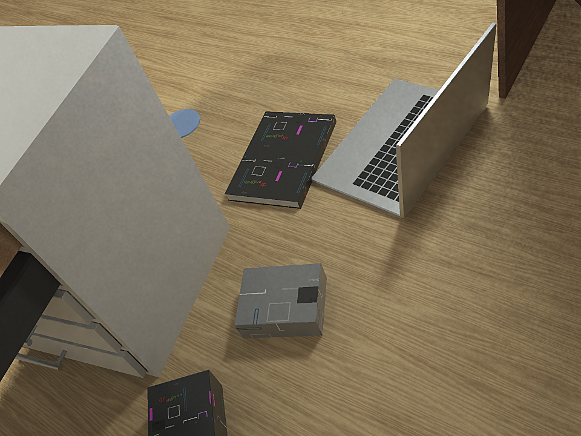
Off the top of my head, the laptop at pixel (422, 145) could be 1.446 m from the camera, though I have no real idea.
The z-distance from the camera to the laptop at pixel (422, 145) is 1.055 m.
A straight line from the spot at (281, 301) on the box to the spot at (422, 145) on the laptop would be 0.346 m long.
